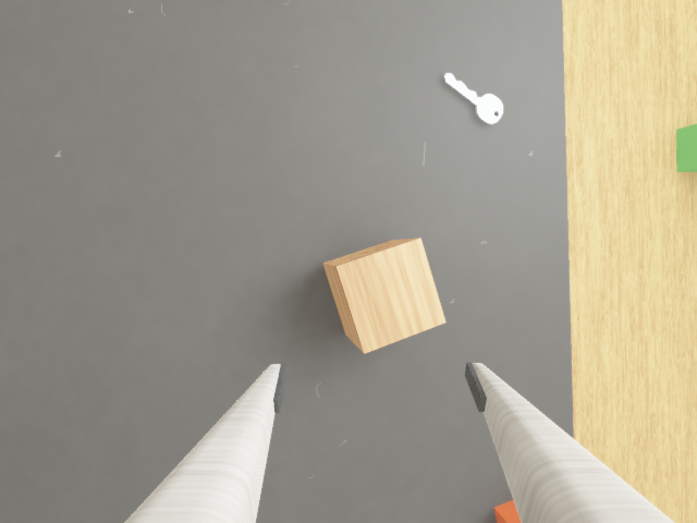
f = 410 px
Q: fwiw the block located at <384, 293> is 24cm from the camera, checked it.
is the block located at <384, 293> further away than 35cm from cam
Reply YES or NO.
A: NO.
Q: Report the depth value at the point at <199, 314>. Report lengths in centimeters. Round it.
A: 27cm.
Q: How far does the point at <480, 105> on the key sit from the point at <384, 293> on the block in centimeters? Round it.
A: 17cm.
